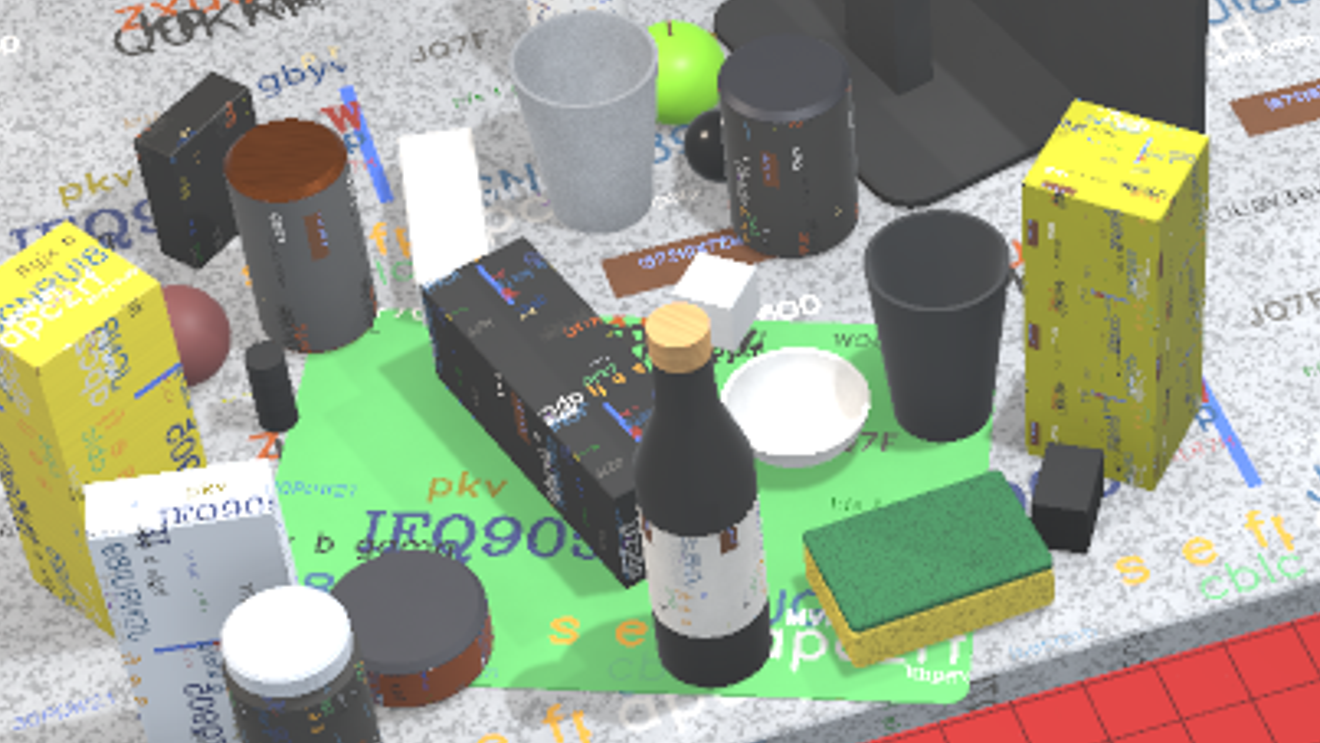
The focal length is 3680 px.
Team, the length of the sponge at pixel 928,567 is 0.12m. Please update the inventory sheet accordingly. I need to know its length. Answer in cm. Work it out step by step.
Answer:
Real size = 12.0 cm (as stated)
Answer: 12.0 cm
